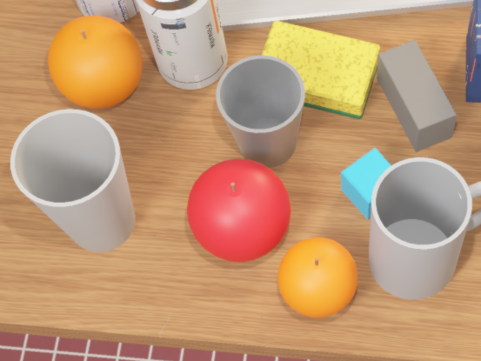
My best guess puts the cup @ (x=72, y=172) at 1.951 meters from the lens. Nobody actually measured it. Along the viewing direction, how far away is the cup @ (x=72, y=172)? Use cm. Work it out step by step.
Actual span: about 7.2 cm
Endpoints: (47, 214), (117, 140)
Span in pixels = sqrt((117 - 47)^2 + (214 - 140)^2) = 102 px
Focal length: about 1000 px
Distance = focal length * actual span / span in pixels = 1000 * 7.2 / 102 = 70.6 cm
